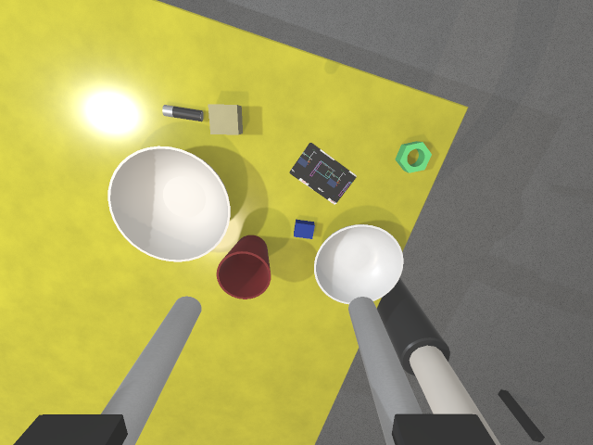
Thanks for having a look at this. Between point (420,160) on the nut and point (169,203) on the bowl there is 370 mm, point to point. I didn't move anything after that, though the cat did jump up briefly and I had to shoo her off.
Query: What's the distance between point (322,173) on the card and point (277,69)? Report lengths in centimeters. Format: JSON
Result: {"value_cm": 15}
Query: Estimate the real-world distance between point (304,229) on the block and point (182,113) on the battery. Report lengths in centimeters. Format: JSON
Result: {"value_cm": 22.9}
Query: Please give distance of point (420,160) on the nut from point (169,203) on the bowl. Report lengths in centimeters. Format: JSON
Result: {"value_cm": 37}
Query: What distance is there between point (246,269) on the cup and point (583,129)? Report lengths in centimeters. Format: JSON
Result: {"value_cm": 165.5}
